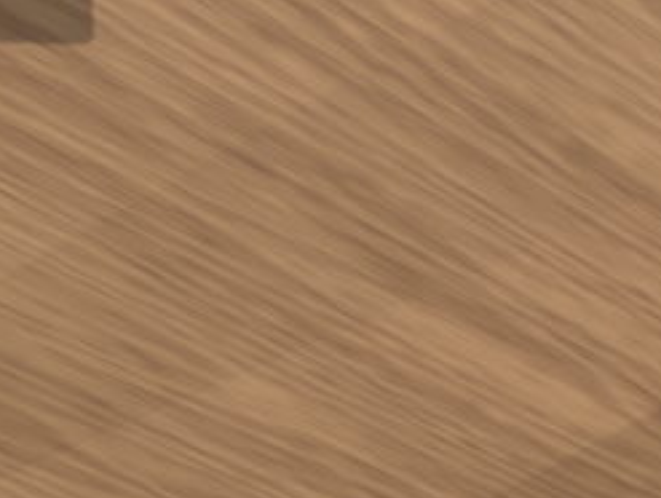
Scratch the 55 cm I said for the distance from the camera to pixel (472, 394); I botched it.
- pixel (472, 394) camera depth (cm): 47.6
